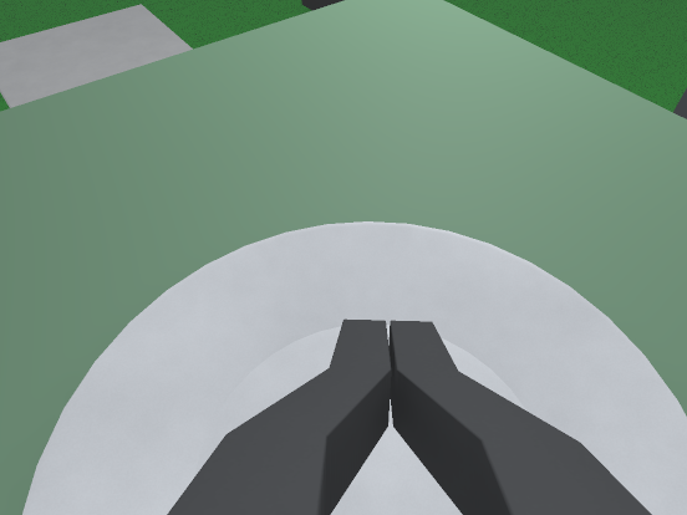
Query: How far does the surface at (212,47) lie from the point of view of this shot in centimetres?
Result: 46.7
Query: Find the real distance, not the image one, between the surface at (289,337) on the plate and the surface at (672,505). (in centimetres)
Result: 17.9
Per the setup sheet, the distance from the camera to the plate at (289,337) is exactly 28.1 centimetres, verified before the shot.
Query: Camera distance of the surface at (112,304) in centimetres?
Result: 30.5
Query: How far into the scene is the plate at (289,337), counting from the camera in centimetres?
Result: 28.1
